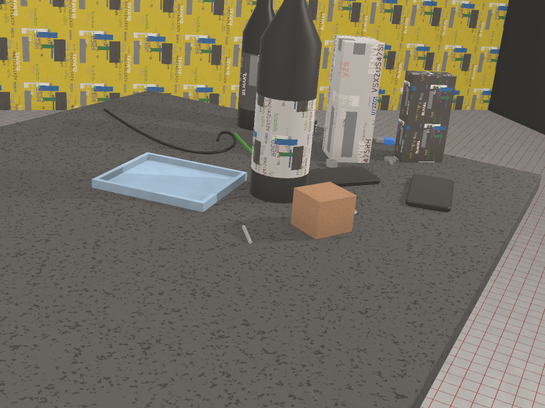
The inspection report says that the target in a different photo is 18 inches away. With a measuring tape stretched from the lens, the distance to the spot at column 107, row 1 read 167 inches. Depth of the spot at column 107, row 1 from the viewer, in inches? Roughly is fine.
It's 167 inches.

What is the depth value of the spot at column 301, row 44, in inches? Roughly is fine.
38 inches.

